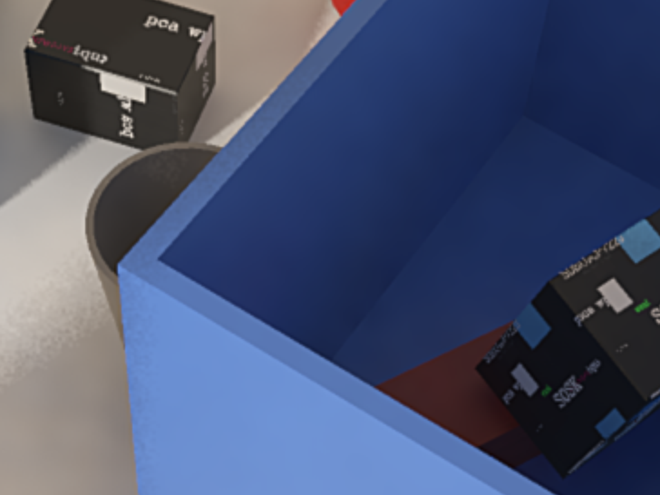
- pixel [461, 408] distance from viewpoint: 73 cm
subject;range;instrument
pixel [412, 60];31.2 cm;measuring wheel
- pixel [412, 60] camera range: 31.2 cm
